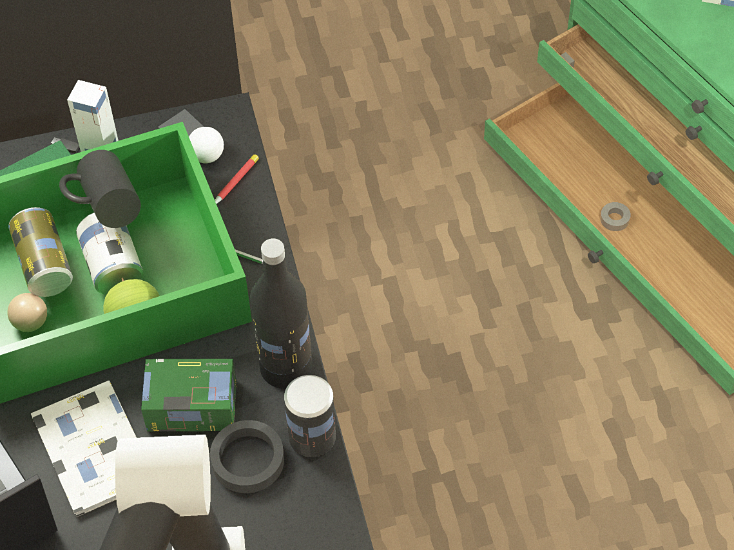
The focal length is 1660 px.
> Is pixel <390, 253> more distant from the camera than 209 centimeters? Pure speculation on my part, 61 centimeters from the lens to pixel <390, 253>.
Yes
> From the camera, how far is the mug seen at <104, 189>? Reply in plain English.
It's 239 centimeters away.
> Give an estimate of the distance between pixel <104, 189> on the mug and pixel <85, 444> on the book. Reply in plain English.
Straight line: 37 centimeters.
